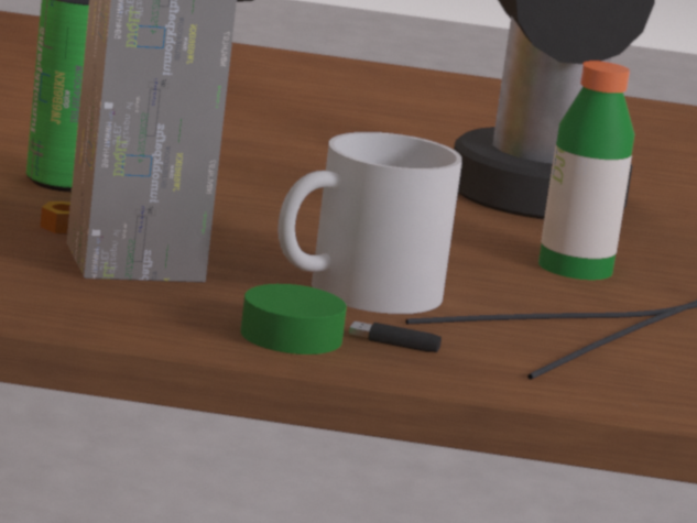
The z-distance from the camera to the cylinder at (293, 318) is 148 cm.
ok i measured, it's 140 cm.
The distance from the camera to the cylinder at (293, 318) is 140 cm.
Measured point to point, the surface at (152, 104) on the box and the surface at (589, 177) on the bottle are 29 cm apart.
